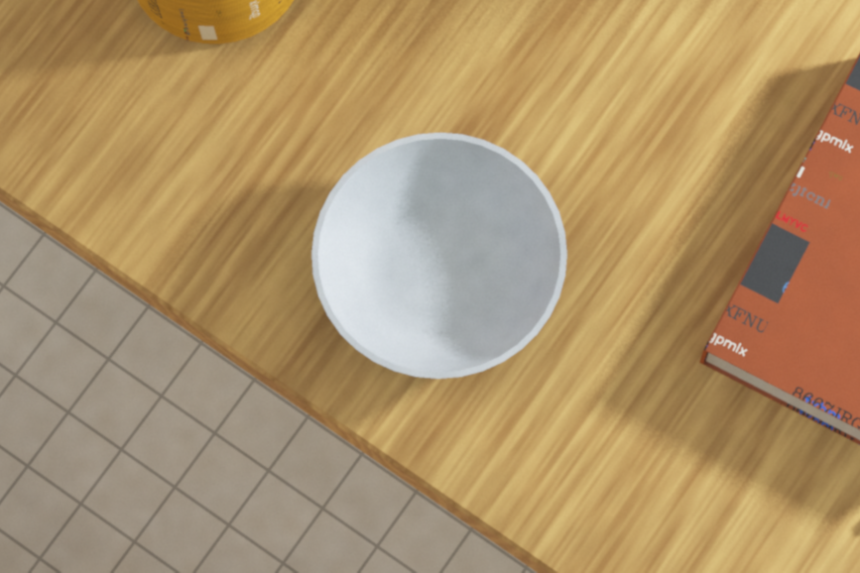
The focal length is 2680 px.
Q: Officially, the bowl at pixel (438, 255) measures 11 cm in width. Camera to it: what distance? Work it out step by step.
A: Physical size = 11.0 cm (given)
Edge pixels: (327, 199), (552, 311)
Size in the image = √((552 − 327)² + (311 − 199)²) = 251 px
Distance from the camera = focal length × physical size ÷ size in the image = 2680 × 11.0 ÷ 251 = 117.5 cm
